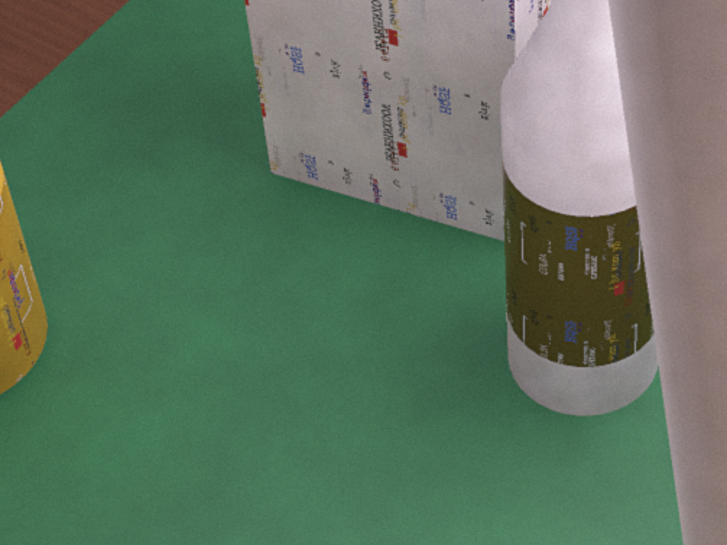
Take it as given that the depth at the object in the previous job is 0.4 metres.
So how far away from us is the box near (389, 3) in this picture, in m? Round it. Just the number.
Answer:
1
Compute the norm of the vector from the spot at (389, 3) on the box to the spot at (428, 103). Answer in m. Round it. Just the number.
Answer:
0.06
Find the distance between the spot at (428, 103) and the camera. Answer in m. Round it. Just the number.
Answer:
1.04
